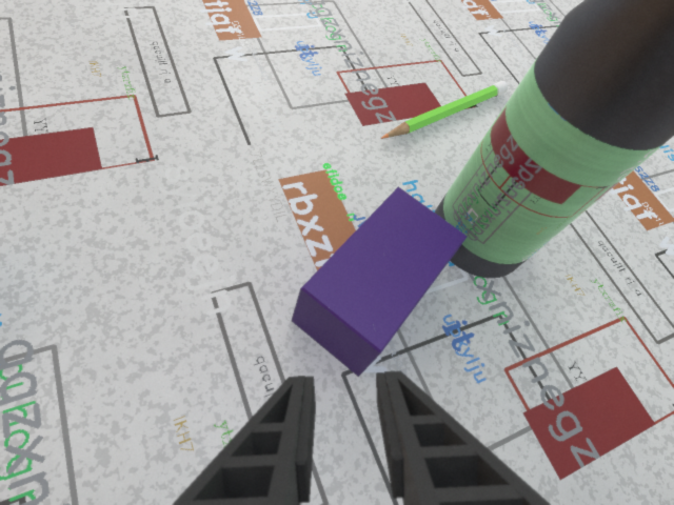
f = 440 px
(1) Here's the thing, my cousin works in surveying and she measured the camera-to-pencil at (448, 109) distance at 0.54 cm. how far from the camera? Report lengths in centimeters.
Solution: 0.54 cm can't be right. It looks like about 25.7 cm.
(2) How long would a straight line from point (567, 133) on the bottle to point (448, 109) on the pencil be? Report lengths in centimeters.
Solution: Roughly 12.8 cm.
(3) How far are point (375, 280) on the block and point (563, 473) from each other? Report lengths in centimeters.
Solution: 10.8 cm or so.
